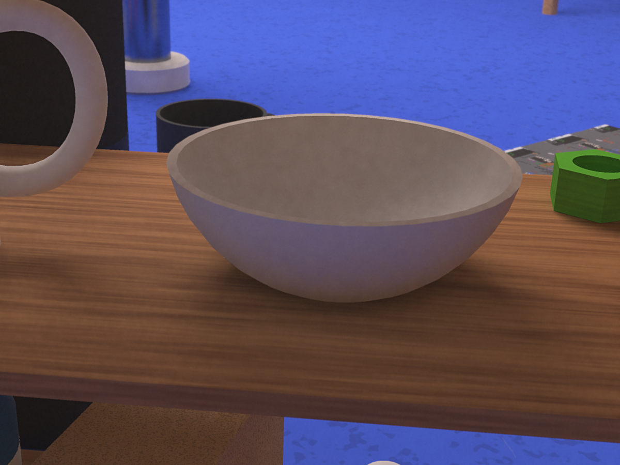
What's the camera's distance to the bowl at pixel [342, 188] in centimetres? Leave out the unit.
33.2

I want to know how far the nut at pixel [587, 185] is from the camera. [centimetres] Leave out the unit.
34.4

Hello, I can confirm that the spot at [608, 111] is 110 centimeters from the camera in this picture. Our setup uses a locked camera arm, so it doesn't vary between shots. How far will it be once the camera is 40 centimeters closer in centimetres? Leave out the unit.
70

